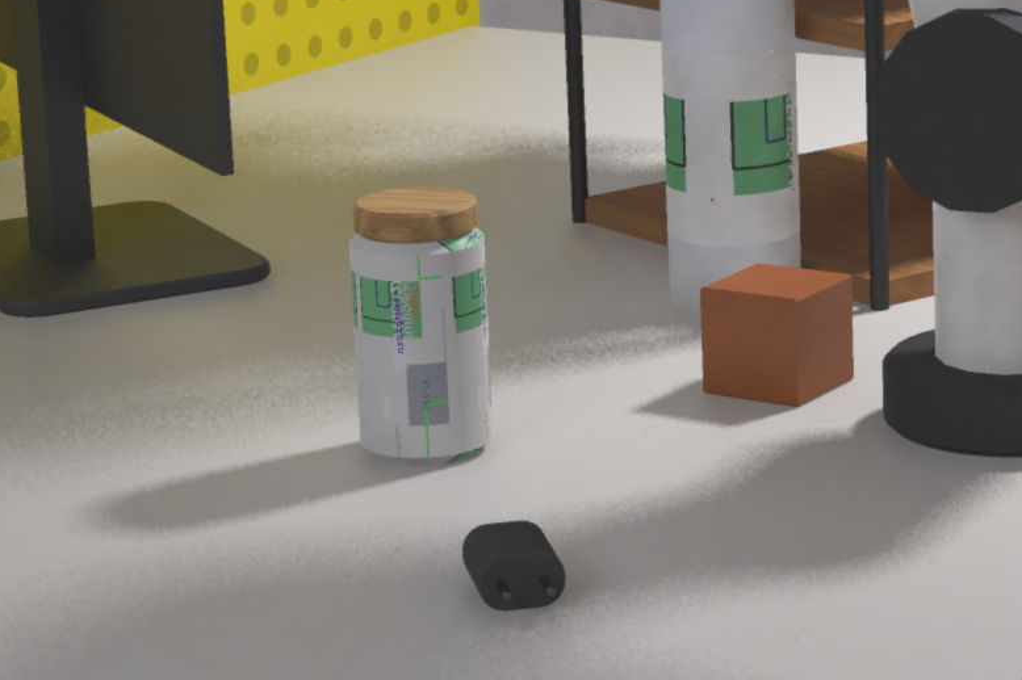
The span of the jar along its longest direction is 0.14 m.
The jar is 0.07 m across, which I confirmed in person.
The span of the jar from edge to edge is 0.07 m.
